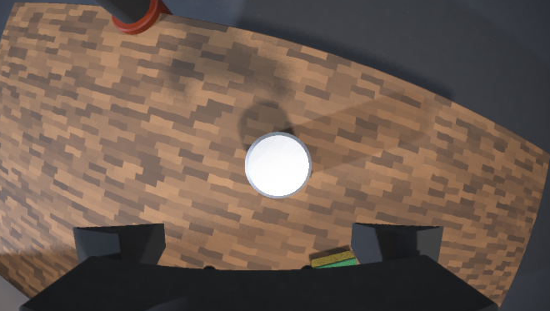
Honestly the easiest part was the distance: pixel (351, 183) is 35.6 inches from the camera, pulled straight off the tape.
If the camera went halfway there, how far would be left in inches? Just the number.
17.8
